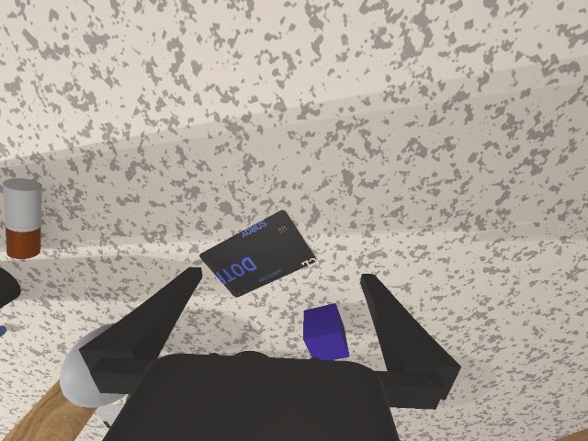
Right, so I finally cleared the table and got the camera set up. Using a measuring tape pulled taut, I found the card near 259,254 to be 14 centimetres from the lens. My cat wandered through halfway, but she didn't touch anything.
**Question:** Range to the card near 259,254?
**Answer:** 14 centimetres.

